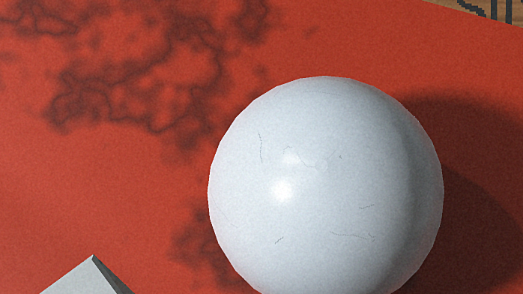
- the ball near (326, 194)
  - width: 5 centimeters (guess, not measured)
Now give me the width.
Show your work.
Distance from the camera ≈ 40.0 cm
Opposite edges: (242, 111), (409, 278)
Size in pixels = sqrt((409 - 242)^2 + (278 - 111)^2) = 236 px
Focal length ≈ 1450 px
Physical size = distance from the camera * size in pixels / focal length = 40.0 * 236 / 1450 = 6.5 cm
